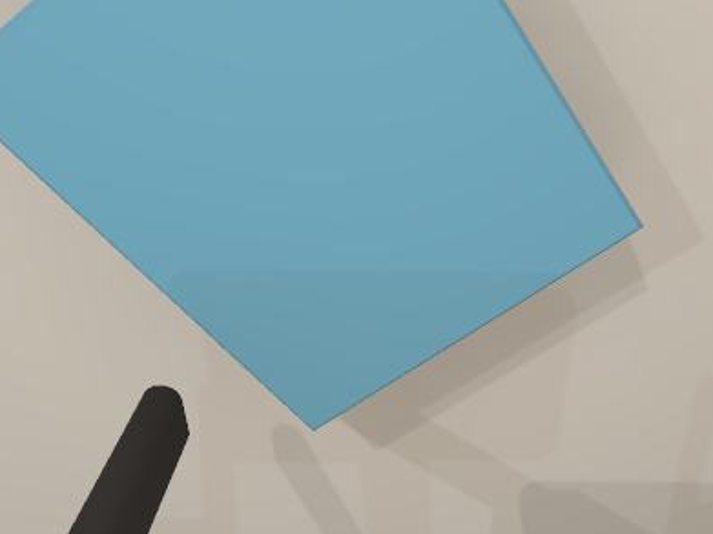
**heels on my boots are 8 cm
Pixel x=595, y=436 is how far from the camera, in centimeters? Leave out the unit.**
15.6

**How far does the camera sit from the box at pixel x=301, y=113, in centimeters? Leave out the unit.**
10

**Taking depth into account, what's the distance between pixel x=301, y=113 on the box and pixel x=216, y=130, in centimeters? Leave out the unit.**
1.2

